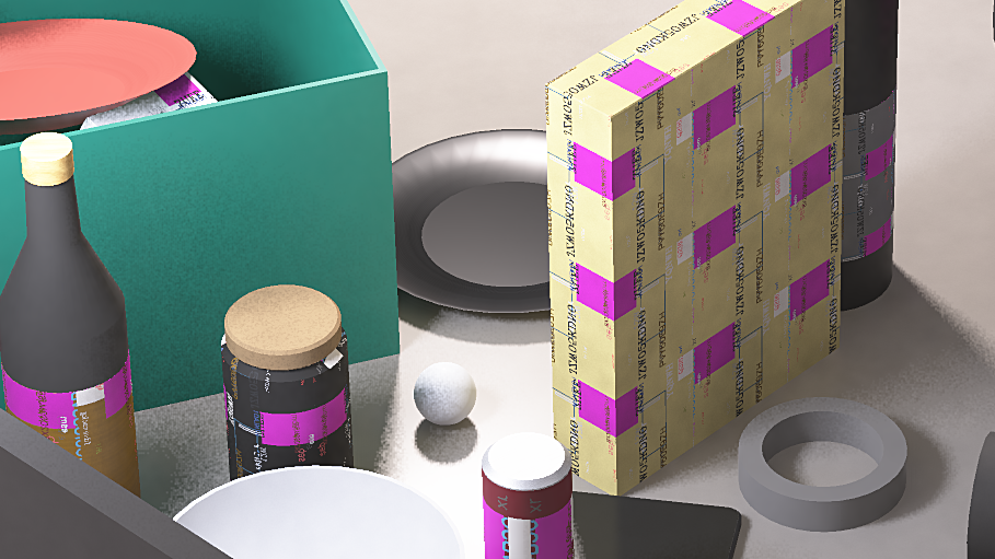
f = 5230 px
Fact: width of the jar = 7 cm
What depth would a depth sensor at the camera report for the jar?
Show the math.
True size = 7.0 cm (given)
Opposite edges: (223, 385), (349, 376)
Apparent size = sqrt((349 - 223)**2 + (385 - 376)**2) = 126 px
Distance from the camera = focal length * true size / apparent size = 5230 * 7.0 / 126 = 290.6 cm
